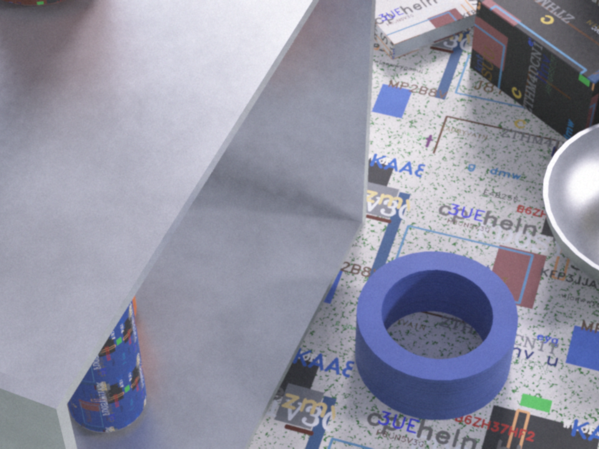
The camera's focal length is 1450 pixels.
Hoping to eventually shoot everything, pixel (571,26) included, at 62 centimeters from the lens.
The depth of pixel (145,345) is 102 centimeters.
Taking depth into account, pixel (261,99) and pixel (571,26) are 27 centimeters apart.
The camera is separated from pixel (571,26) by 113 centimeters.
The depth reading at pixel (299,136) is 105 centimeters.
